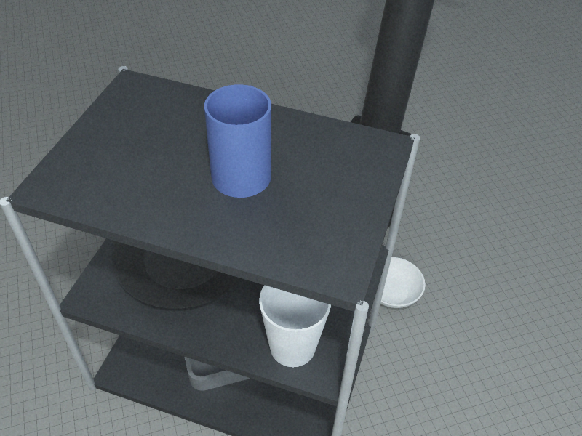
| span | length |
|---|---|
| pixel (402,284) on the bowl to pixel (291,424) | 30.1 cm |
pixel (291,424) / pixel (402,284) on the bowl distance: 30.1 cm.
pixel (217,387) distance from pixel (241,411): 5.1 cm.
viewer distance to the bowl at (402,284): 101.2 cm.
